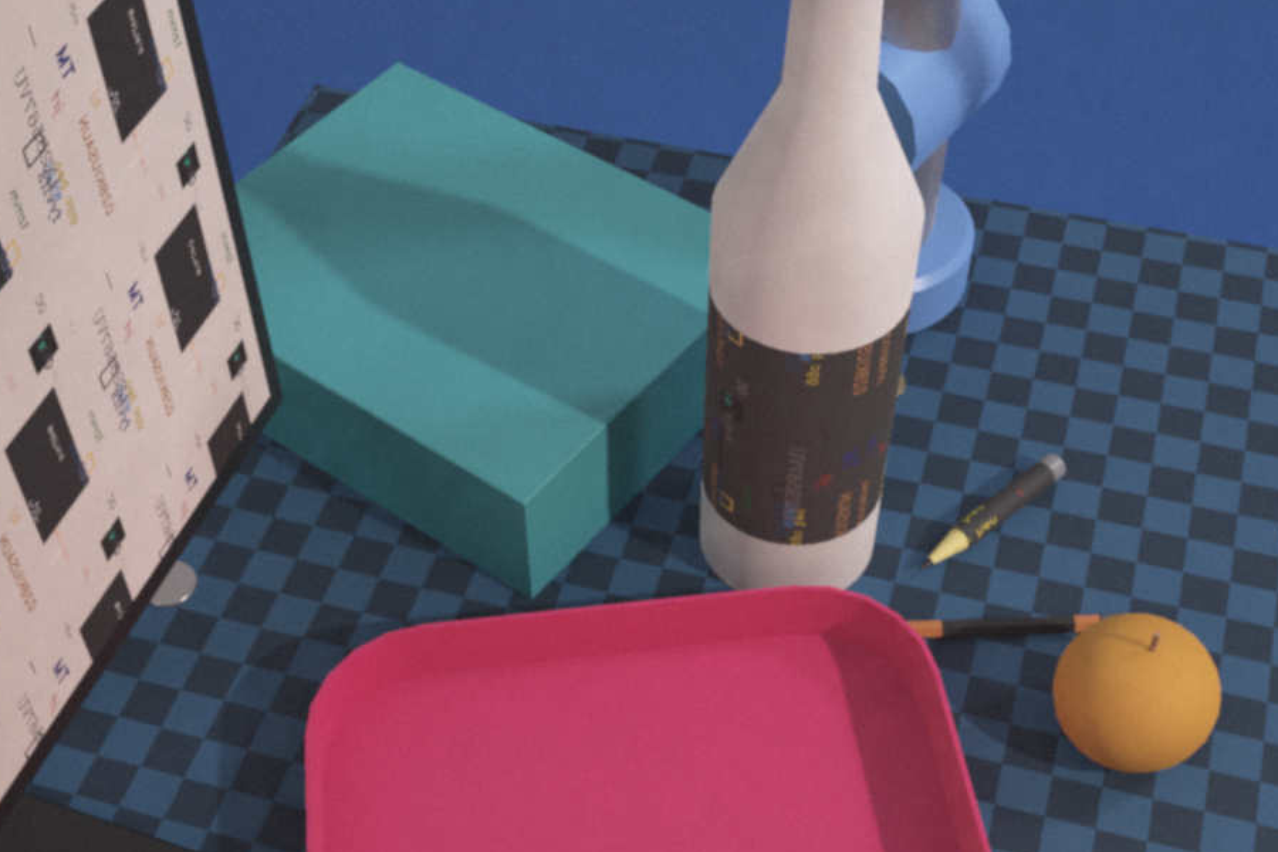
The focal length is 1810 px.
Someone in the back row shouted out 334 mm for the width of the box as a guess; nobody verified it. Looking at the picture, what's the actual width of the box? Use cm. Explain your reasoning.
Depth ≈ 83.6 cm
Opposite edges: (247, 175), (683, 444)
Apparent span = √((683 − 247)² + (444 − 175)²) = 512 px
Actual span = depth × apparent span ÷ focal length = 83.6 × 512 ÷ 1810 = 23.6 cm
